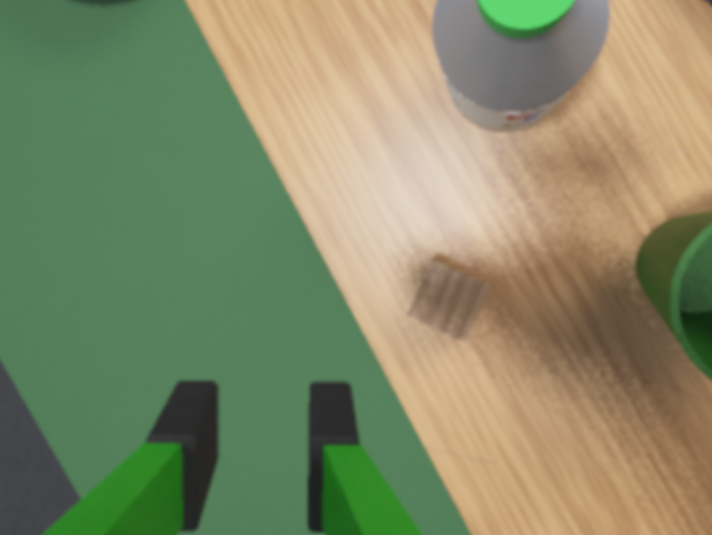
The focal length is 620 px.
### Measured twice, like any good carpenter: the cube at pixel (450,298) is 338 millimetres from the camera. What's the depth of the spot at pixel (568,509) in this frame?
376 millimetres

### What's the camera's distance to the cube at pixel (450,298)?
338 millimetres

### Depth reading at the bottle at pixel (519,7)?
181 millimetres

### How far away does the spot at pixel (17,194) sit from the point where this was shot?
421 millimetres

